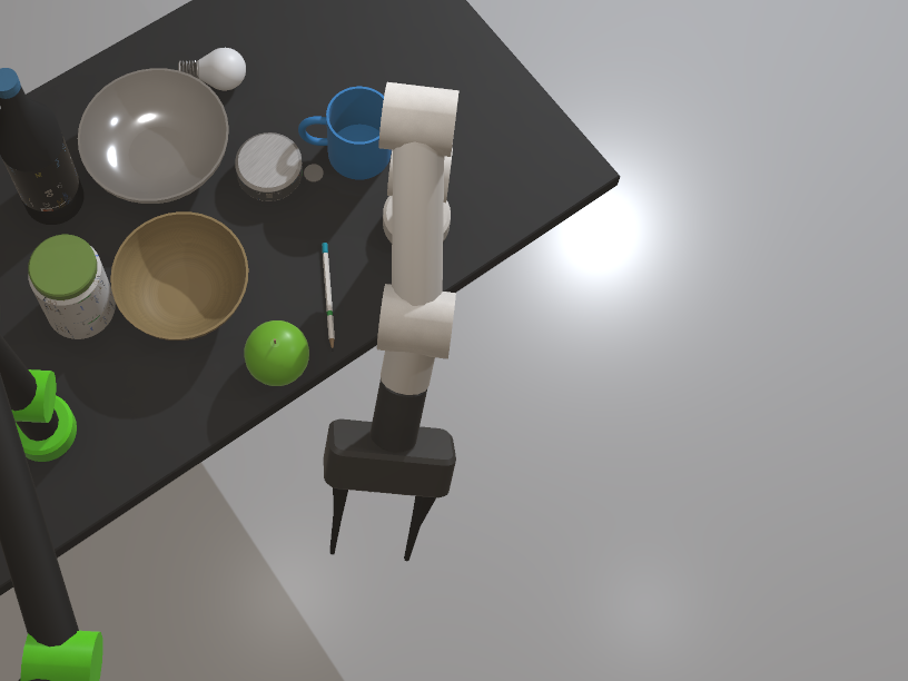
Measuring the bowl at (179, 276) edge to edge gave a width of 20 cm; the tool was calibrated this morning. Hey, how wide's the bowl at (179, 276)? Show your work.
Physical size = 20.0 cm (as stated)
Answer: 20.0 cm
